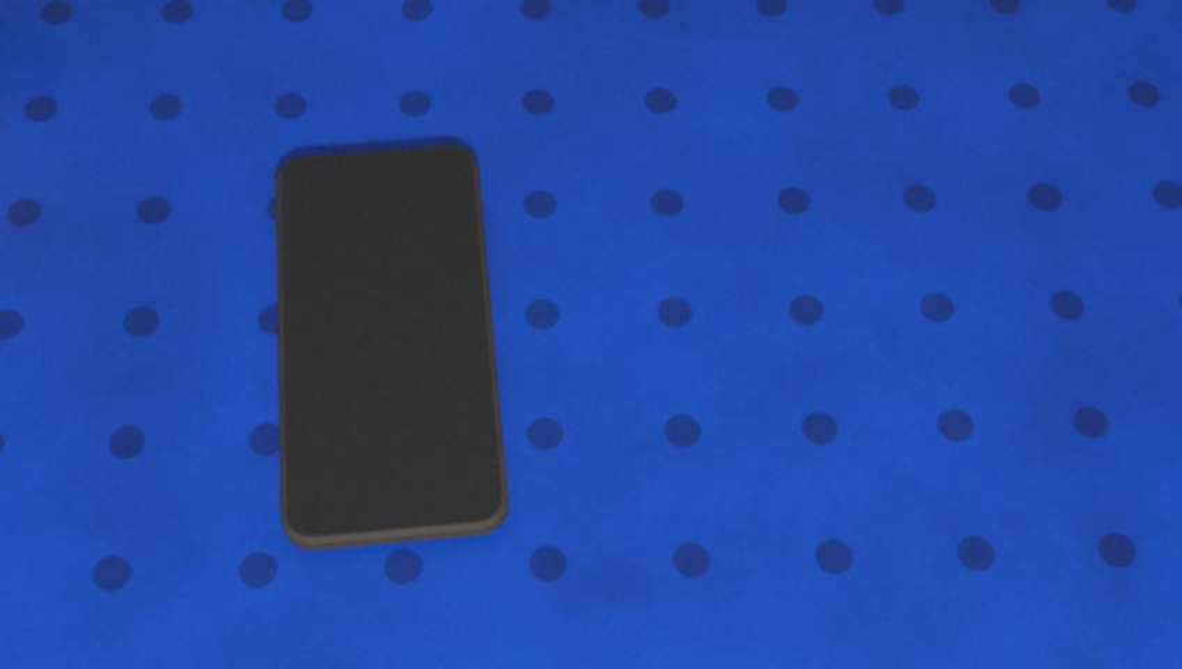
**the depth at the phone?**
approximately 537 millimetres

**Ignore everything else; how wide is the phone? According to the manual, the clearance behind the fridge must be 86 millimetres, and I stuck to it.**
approximately 70 millimetres

